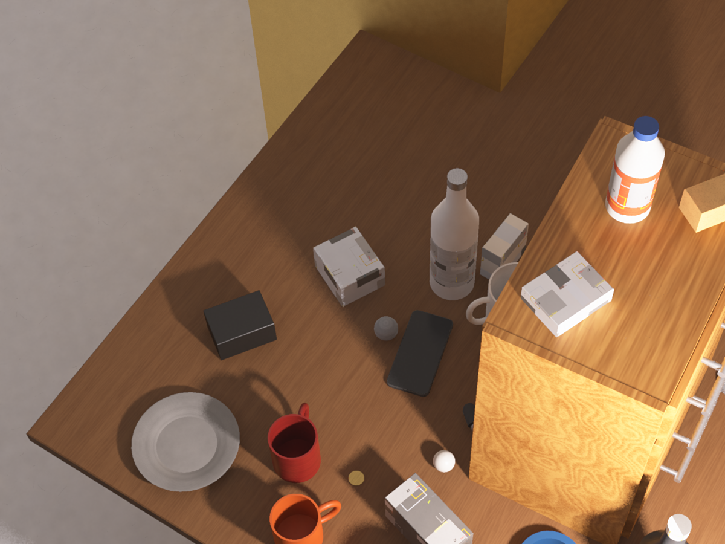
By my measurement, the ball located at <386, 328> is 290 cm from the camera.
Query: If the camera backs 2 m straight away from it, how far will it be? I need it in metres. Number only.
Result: 4.9
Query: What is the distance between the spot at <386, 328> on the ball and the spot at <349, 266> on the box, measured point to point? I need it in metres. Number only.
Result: 0.16
